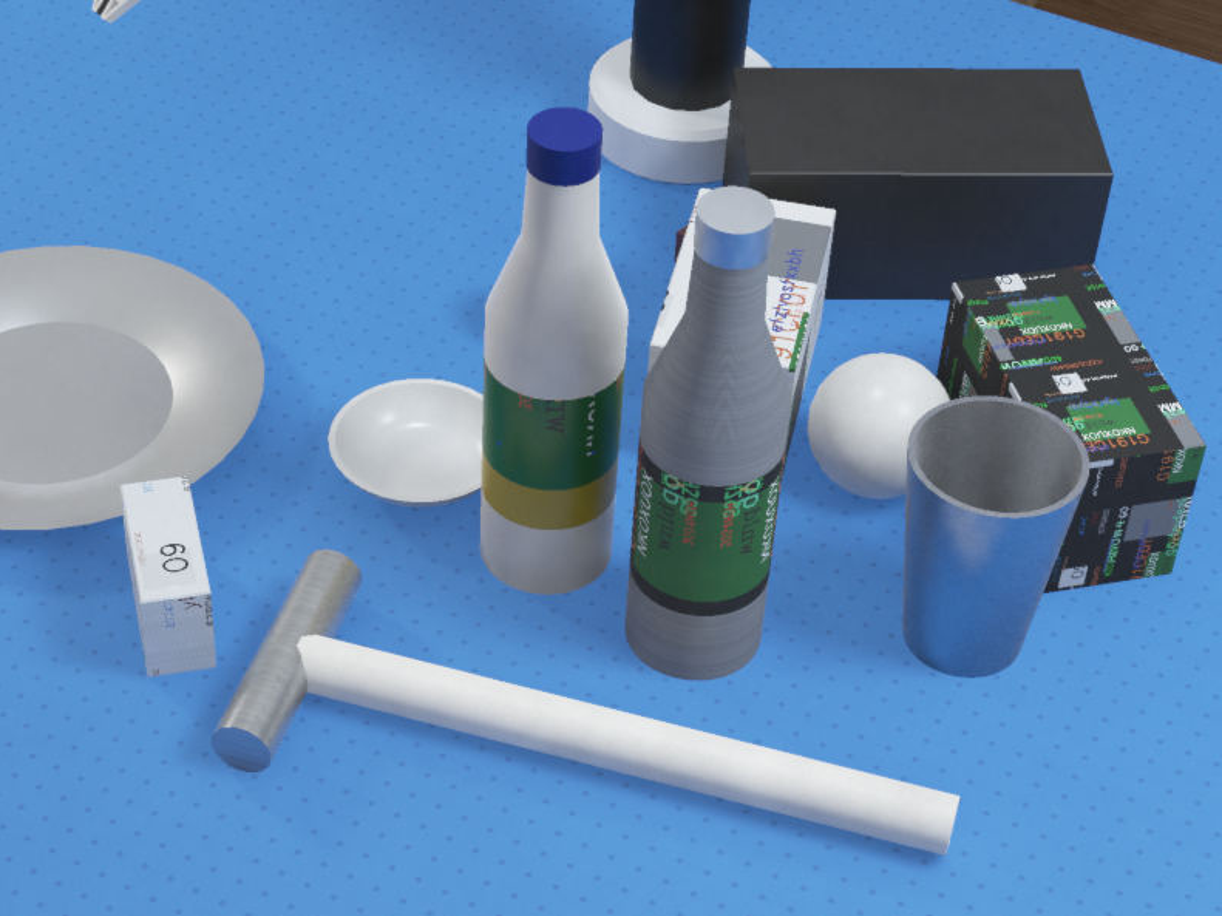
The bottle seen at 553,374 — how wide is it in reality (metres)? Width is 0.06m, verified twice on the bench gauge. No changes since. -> I'll go with the given 0.06m.
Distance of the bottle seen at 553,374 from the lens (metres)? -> The depth is 1.119m.
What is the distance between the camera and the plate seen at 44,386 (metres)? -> The depth is 1.303m.
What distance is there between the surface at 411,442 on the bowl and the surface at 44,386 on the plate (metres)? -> Straight line: 0.186m.
